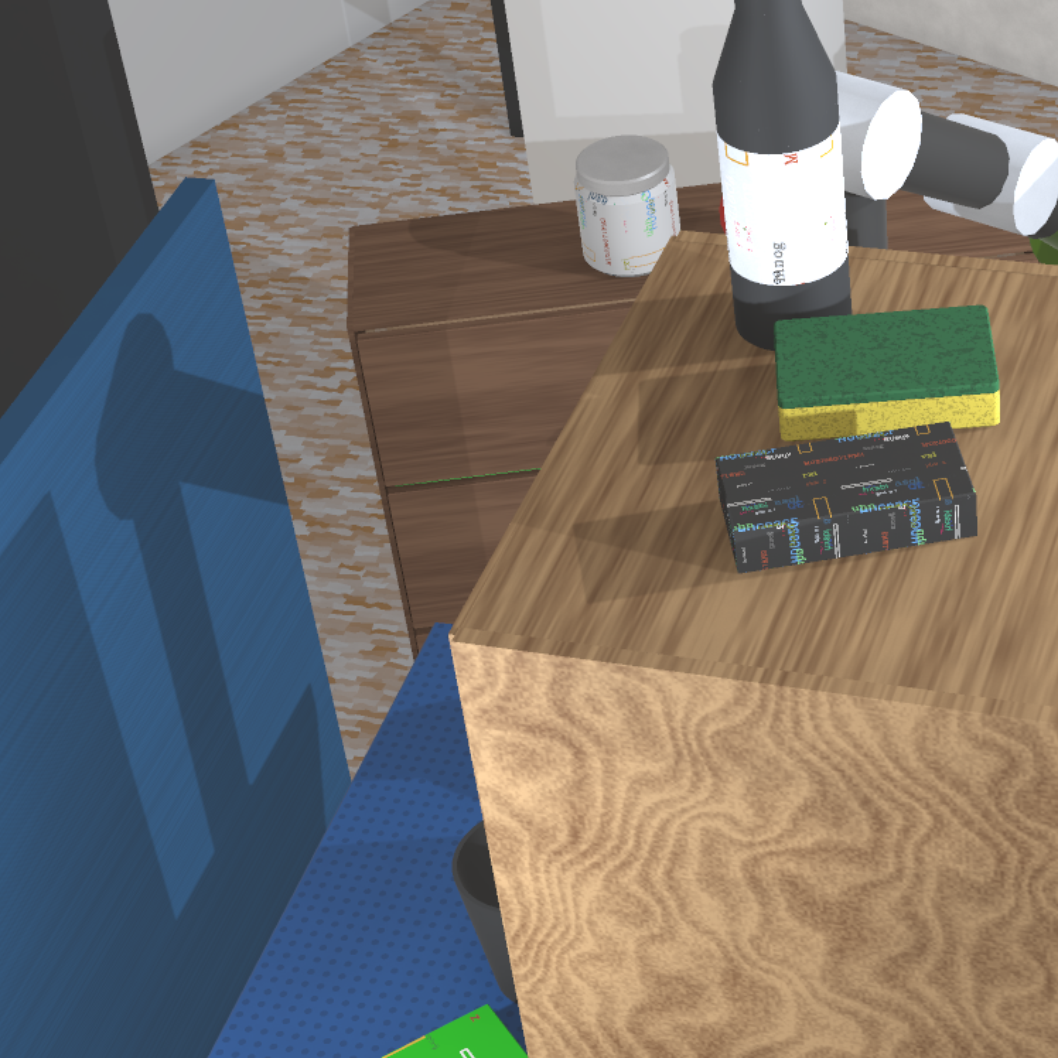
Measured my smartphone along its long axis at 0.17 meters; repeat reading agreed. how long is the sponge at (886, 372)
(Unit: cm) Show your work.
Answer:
Distance from the camera ≈ 135.9 cm
Endpoints: (777, 381), (996, 364)
Span in pixels = √((996 - 777)² + (381 - 364)²) = 220 px
Focal length ≈ 2830 px
True span = distance from the camera × span in pixels / focal length = 135.9 × 220 / 2830 = 10.6 cm
